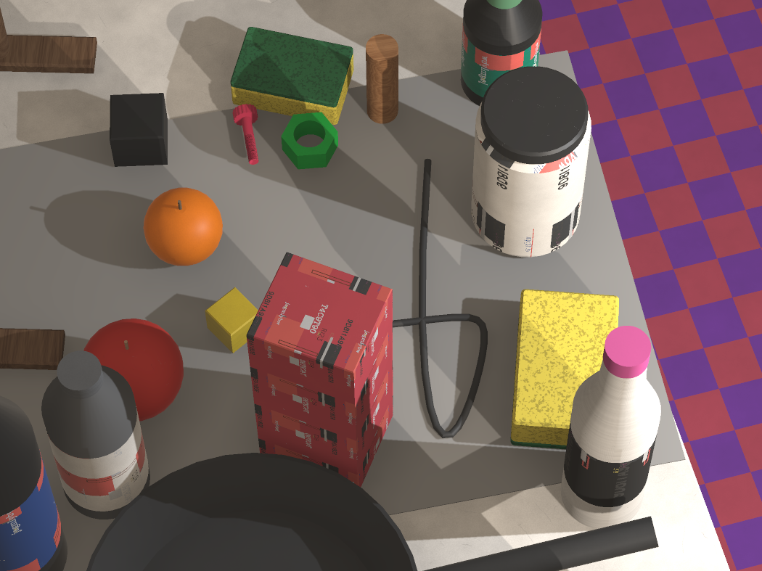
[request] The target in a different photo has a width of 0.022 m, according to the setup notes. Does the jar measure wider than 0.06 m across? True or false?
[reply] true
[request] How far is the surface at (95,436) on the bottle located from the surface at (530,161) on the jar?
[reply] roughly 0.37 m
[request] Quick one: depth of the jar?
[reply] roughly 1.77 m
